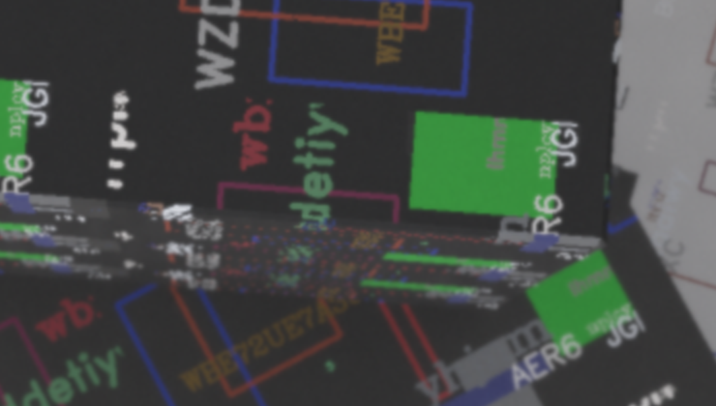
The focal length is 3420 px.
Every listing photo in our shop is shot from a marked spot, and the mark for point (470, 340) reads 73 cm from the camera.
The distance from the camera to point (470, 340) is 73 cm.
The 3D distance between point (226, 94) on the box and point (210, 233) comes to 4 cm.
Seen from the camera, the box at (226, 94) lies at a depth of 52 cm.
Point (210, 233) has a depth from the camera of 56 cm.
